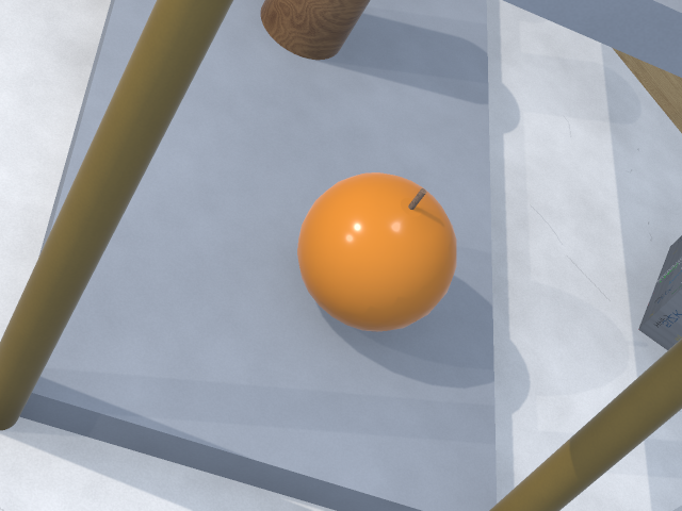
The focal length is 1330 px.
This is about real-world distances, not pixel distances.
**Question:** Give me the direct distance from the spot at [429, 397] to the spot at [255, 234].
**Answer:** Around 9.7 cm.

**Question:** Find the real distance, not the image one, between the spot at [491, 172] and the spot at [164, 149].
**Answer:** Around 18.6 cm.

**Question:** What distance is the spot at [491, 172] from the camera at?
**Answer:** Around 66.6 cm.

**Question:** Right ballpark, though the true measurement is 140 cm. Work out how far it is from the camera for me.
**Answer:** 140 cm.

